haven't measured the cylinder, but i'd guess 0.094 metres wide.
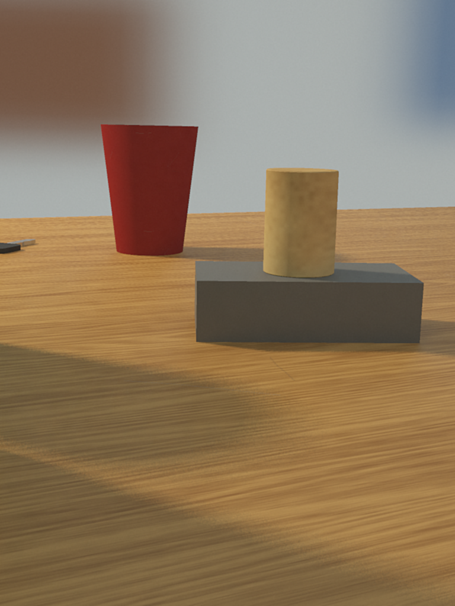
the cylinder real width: 0.029 metres
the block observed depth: 0.335 metres
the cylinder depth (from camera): 0.335 metres
